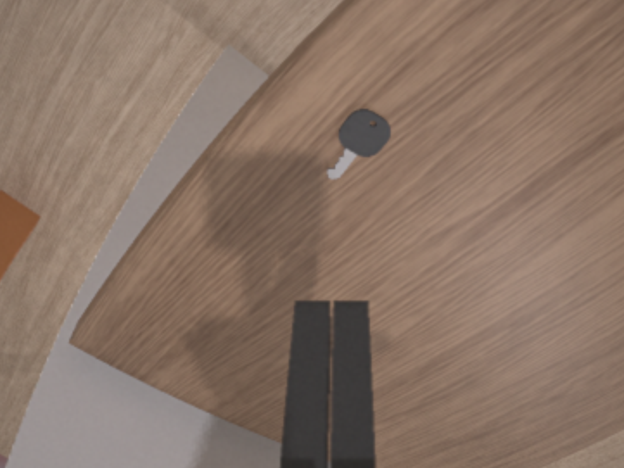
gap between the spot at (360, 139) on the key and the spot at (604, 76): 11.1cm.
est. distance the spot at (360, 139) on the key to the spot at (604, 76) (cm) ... 11.1
